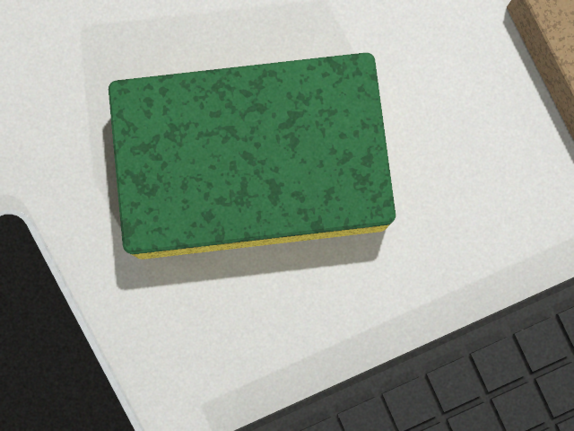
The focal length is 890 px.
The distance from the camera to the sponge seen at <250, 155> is 0.34 m.
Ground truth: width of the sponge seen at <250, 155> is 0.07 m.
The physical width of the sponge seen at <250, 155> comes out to 0.07 m.
